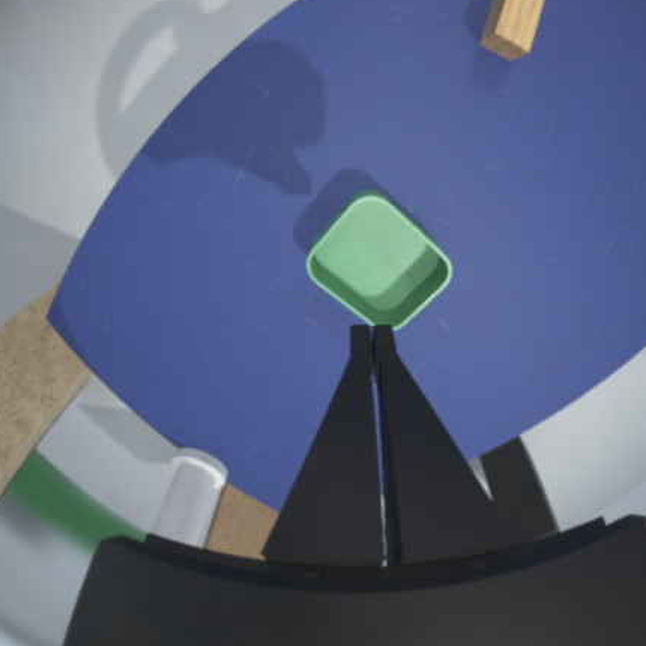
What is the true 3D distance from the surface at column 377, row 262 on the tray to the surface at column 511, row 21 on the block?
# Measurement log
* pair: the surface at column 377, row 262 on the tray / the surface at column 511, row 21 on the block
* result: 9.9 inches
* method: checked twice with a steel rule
9.9 inches
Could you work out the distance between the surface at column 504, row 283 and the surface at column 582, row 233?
roughly 4.3 inches
